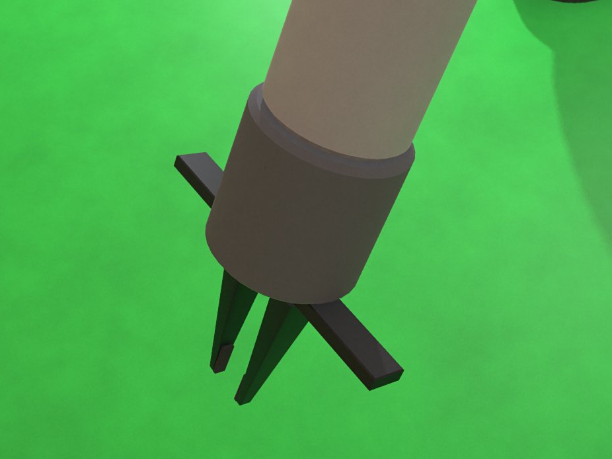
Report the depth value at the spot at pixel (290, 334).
I'd estimate 0.356m.
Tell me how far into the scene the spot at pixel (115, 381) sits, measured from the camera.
Approximately 0.547m.
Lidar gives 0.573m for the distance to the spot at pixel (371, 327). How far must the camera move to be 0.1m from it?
That would be 0.473m.
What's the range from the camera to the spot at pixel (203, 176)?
0.375m.
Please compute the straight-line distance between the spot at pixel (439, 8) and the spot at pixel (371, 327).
0.324m
